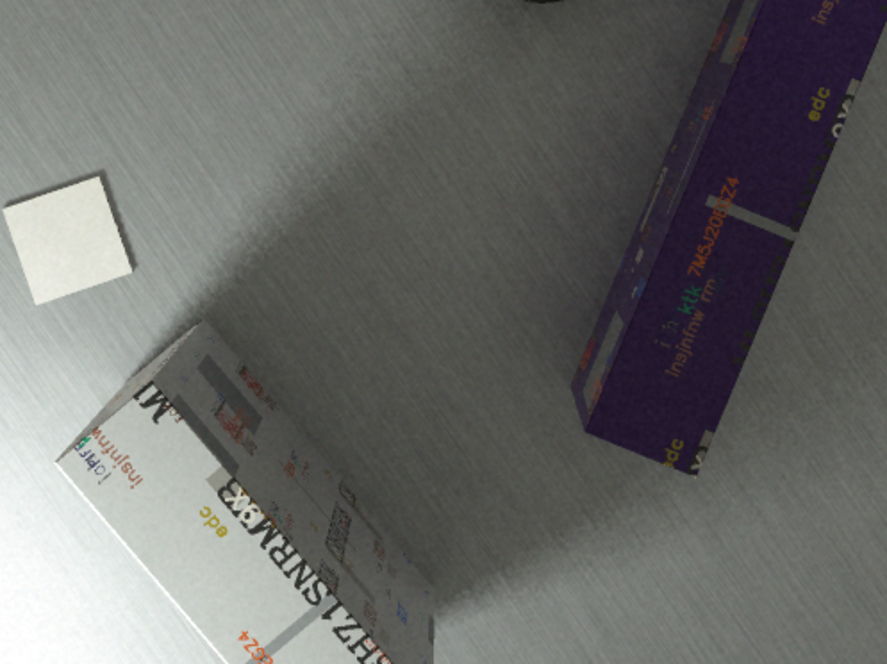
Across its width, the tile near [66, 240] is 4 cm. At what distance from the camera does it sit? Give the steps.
Physical size = 4.0 cm (your figure)
Endpoints: (20, 256), (115, 224)
Apparent size = √((115 − 20)² + (256 − 224)²) = 100 px
Focal length ≈ 3220 px
Depth = focal length × physical size / apparent size = 3220 × 4.0 / 100 = 128.8 cm
